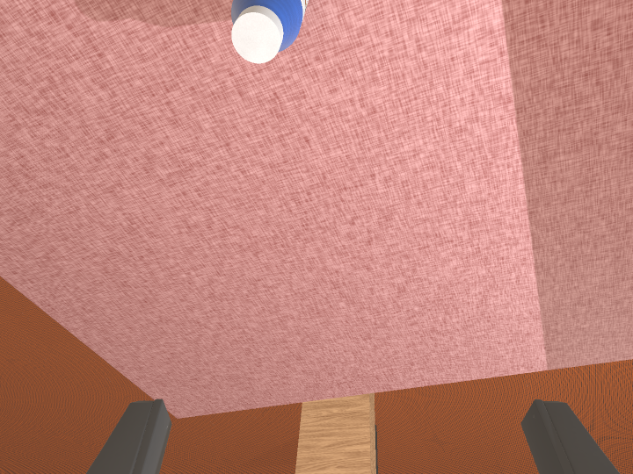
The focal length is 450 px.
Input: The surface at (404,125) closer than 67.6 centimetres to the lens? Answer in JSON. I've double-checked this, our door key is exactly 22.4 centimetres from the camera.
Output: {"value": true}
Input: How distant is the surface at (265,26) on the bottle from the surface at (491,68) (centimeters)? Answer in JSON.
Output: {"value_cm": 23.1}
